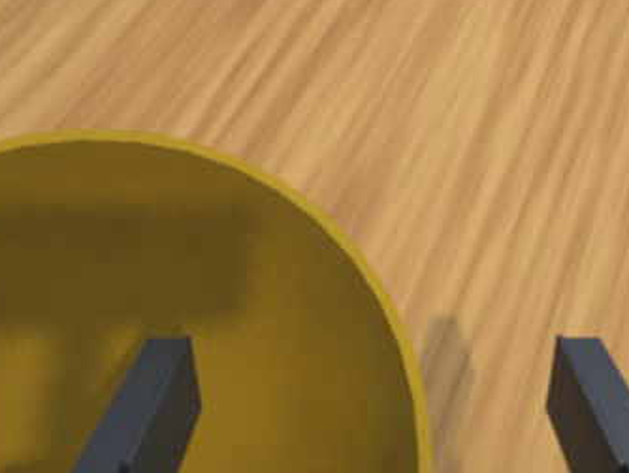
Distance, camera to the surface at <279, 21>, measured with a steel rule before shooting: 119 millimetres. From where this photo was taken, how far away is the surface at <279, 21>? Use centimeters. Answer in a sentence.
In camera coordinates, the surface at <279, 21> has a depth of 11.9 centimetres.
